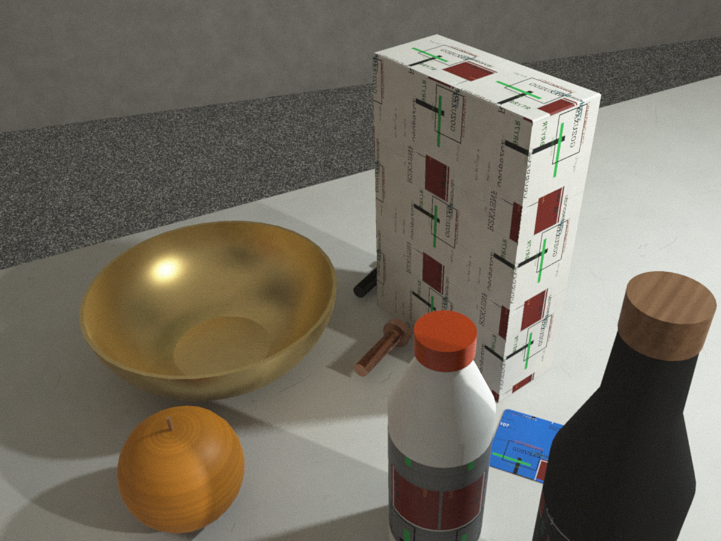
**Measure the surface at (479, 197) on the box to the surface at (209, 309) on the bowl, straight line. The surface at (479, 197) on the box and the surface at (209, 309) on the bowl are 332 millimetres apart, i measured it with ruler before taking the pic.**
332 millimetres

